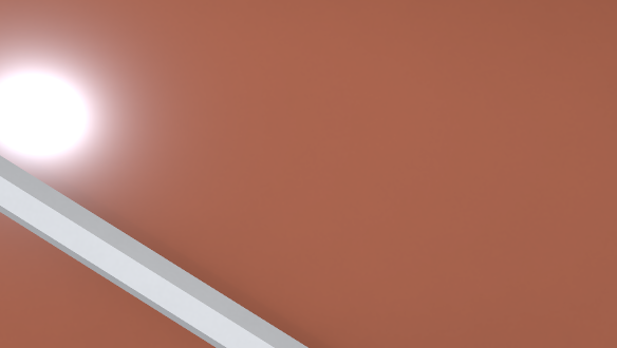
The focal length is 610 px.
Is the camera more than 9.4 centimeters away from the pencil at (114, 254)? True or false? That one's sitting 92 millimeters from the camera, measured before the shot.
False.

